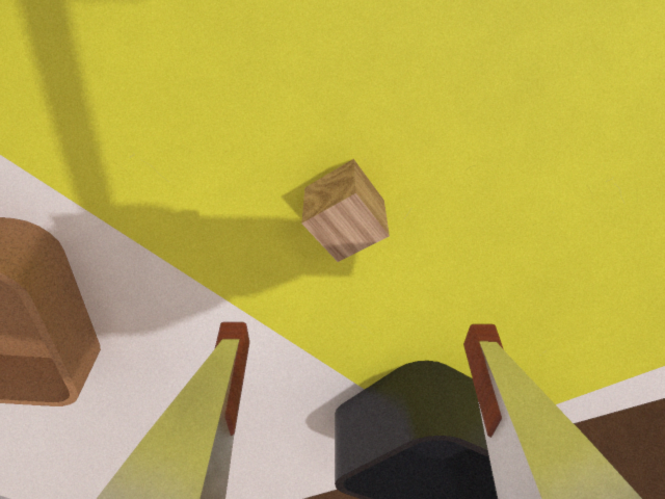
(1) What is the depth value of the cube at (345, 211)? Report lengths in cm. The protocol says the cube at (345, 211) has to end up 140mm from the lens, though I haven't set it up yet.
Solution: ~18.1 centimeters
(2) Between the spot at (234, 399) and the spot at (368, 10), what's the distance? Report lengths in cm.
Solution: ~13.6 centimeters
